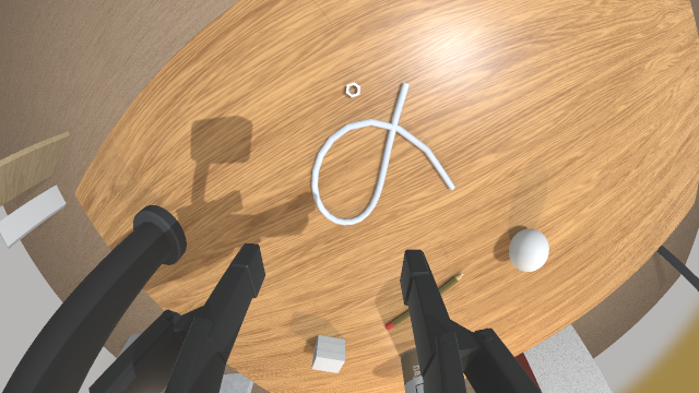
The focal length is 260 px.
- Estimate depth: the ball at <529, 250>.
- 25.7 centimeters
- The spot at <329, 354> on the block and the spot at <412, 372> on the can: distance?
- 14.5 centimeters
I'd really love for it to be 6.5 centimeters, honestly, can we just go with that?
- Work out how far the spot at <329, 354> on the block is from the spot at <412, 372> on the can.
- 14.5 centimeters
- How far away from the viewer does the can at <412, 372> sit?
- 35.8 centimeters
